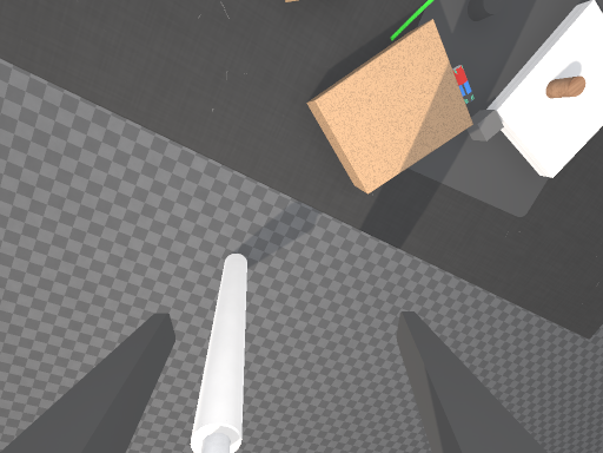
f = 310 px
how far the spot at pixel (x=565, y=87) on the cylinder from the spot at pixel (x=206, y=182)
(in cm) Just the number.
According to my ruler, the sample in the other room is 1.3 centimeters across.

100.1

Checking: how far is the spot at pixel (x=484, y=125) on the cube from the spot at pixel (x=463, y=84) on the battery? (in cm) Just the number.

6.4

